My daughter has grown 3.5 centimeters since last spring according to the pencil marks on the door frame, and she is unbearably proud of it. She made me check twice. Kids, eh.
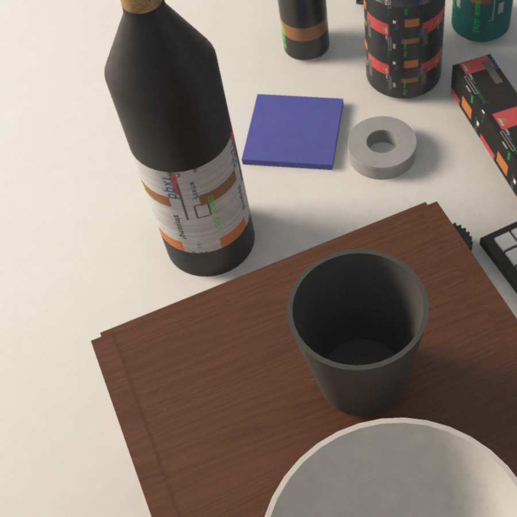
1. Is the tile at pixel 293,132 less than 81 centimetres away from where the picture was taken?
no
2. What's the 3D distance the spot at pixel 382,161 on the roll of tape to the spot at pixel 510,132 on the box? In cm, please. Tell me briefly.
13.1 centimetres or so.
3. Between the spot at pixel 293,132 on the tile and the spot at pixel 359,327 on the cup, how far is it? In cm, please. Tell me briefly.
Close to 43 centimetres.
